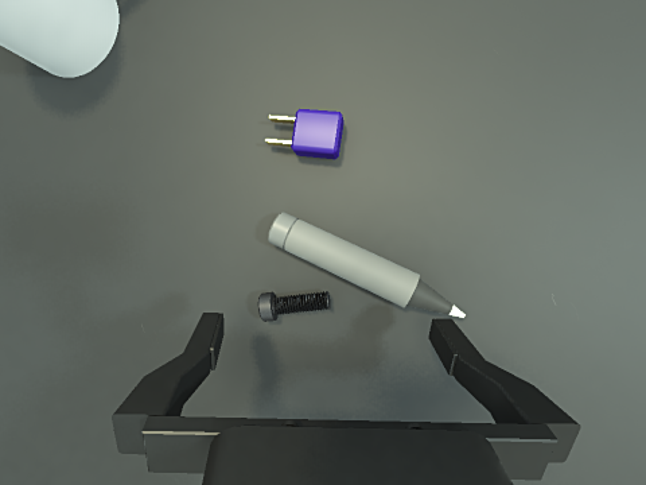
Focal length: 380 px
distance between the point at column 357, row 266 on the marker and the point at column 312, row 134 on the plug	7.1 centimeters
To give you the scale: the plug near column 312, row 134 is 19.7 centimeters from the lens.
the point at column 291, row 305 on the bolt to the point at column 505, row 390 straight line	10.4 centimeters
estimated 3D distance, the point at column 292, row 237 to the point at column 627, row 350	16.5 centimeters
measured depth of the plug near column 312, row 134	19.7 centimeters
